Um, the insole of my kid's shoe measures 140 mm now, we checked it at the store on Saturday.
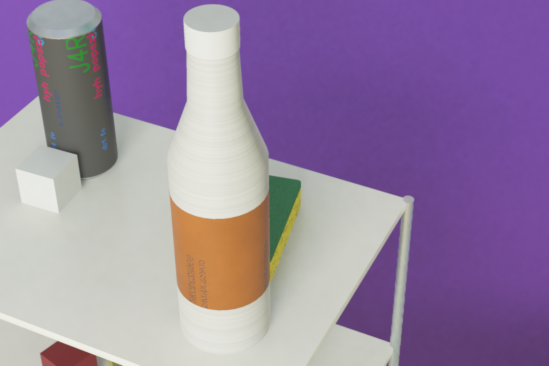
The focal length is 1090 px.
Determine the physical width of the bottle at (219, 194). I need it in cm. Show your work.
Depth ≈ 63.5 cm
Edge pixels: (168, 180), (268, 178)
Size in the image = √((268 − 168)² + (180 − 178)²) = 100 px
True size = depth × size in the image ÷ focal length = 63.5 × 100 ÷ 1090 = 5.8 cm
